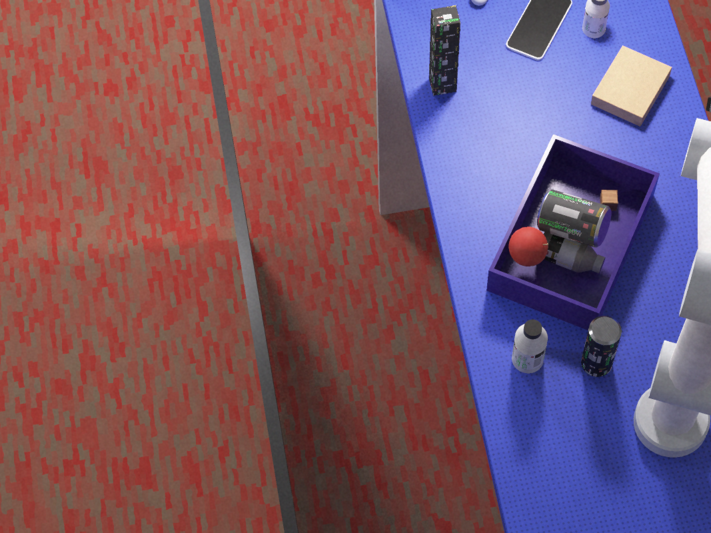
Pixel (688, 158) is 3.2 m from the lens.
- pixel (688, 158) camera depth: 3.2 m
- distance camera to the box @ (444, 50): 3.74 m
